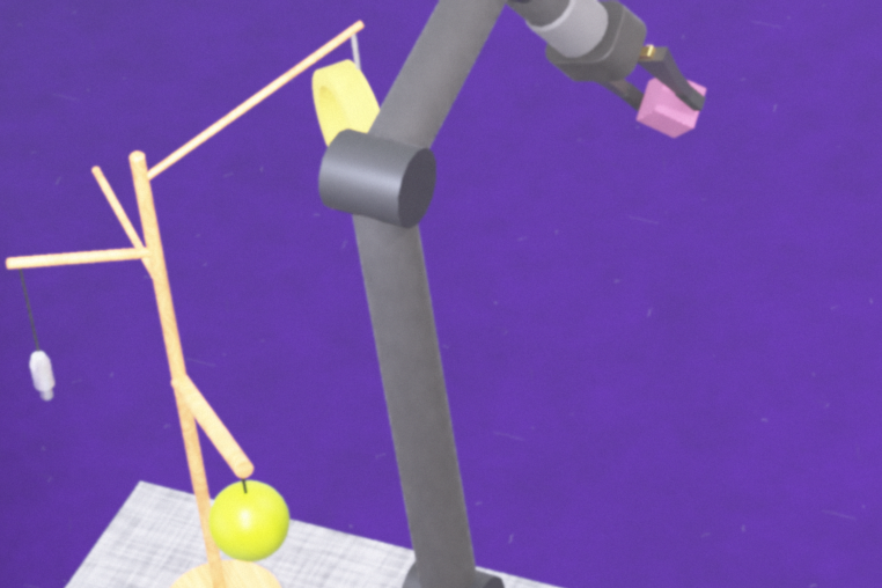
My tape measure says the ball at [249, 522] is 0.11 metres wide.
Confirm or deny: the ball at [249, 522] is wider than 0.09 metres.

Yep.

